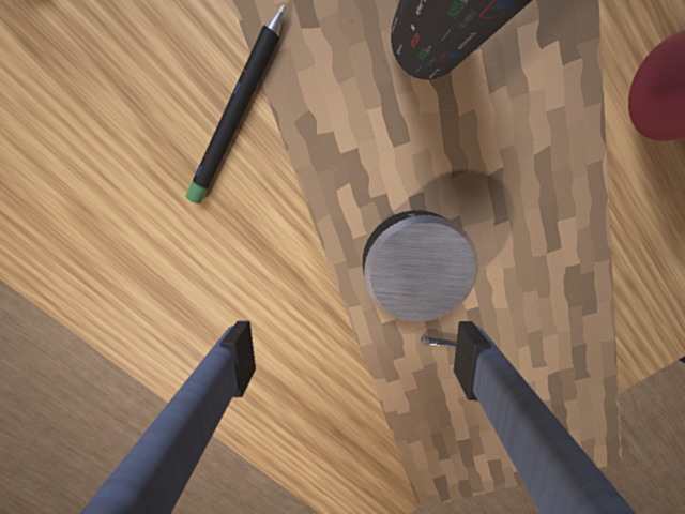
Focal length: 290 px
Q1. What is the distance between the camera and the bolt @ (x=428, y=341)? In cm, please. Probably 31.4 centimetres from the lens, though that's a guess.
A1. 25.8 centimetres from the camera.

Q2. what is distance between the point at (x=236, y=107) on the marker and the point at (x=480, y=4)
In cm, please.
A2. That's roughly 15.4 centimetres.

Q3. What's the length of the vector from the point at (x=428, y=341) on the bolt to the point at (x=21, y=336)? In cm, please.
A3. Approximately 167.7 centimetres.

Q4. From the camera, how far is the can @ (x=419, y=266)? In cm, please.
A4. Around 20.8 centimetres.

